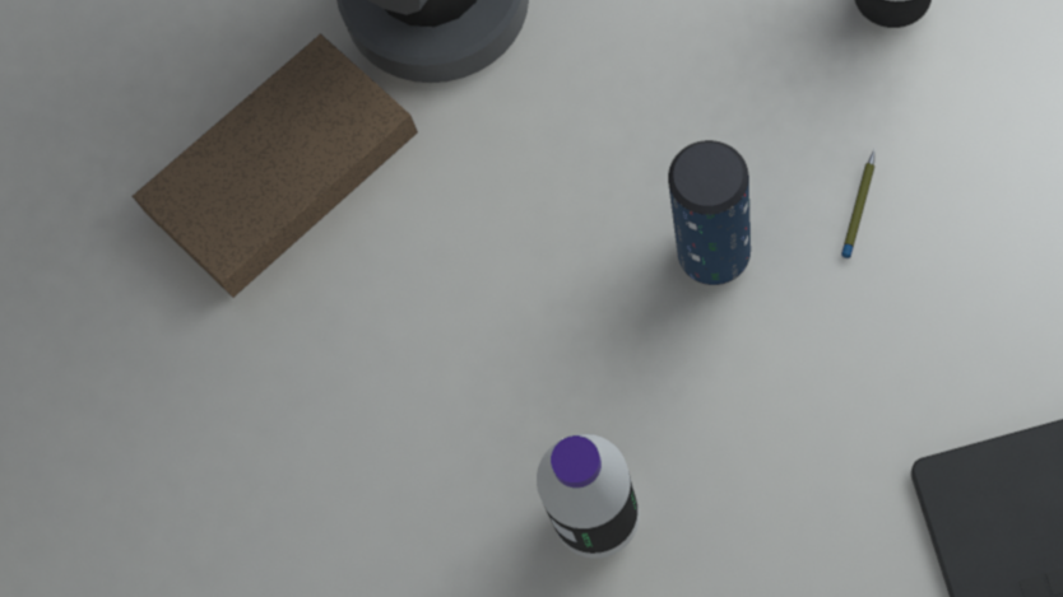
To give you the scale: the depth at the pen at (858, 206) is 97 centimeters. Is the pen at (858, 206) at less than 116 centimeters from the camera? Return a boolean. true
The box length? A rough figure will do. about 14 centimeters
